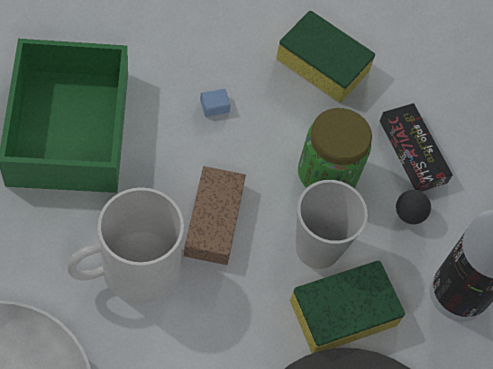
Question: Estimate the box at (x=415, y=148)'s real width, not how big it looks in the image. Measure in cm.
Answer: Around 4.7 centimetres across.

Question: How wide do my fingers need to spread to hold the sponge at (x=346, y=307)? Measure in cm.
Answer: roughly 7 centimetres

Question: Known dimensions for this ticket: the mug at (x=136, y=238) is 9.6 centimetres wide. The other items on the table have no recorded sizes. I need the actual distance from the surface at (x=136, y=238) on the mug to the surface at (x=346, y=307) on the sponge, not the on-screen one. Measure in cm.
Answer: Straight line: 25.5 centimetres.

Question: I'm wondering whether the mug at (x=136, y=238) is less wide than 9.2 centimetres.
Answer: no

